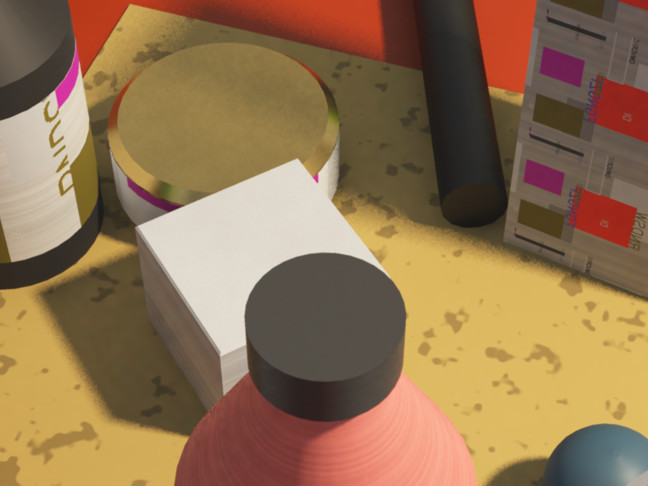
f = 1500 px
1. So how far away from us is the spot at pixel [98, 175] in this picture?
Approximately 54.8 centimetres
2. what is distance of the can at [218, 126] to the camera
Approximately 54.2 centimetres
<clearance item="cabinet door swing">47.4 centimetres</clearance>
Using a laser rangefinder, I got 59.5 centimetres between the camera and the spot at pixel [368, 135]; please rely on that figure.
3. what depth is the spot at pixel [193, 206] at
Approximately 50.2 centimetres
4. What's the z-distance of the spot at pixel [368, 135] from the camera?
59.5 centimetres
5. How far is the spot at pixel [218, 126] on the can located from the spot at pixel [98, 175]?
Approximately 4.9 centimetres
